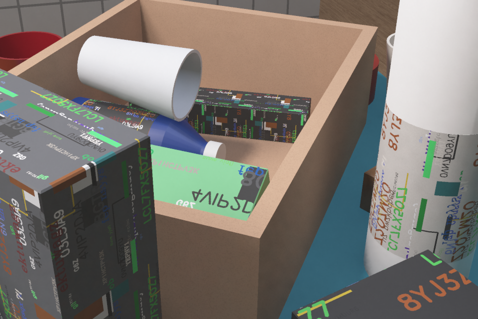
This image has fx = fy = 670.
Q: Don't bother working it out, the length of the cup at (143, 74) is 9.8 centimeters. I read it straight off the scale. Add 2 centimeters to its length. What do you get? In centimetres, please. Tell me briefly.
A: Going by the figure you gave, it's 11.8 centimeters.
